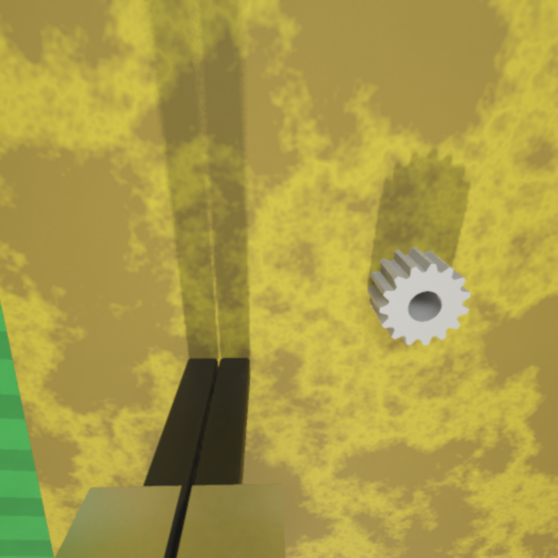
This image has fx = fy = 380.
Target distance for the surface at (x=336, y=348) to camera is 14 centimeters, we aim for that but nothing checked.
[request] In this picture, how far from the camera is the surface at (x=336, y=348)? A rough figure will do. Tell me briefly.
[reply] The distance between the lens and the surface at (x=336, y=348) is 16 centimeters.
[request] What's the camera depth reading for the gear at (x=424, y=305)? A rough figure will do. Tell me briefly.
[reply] Seen from the camera, the gear at (x=424, y=305) lies at a depth of 14 centimeters.
